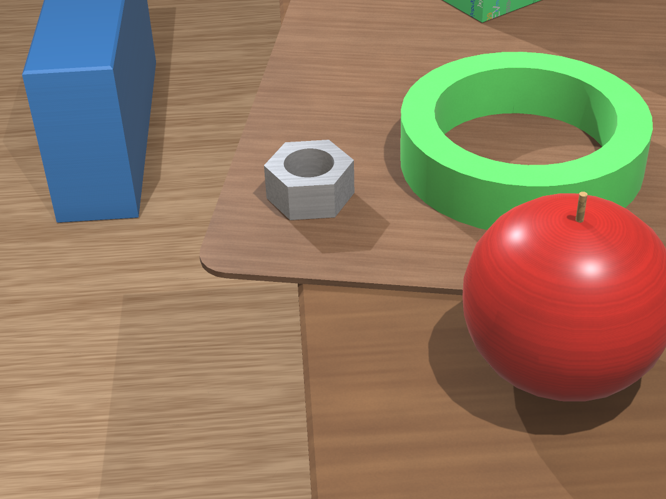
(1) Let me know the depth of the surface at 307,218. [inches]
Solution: about 17.8 in
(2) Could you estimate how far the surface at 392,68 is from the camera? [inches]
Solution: about 21.5 in
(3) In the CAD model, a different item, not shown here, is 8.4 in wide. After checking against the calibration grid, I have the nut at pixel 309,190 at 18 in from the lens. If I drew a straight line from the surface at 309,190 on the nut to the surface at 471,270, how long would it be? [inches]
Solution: about 4.2 in
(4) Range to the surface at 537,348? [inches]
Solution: about 13.8 in
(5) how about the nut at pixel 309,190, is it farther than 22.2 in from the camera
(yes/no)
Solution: no
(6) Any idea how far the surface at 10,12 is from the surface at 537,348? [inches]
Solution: about 92.7 in
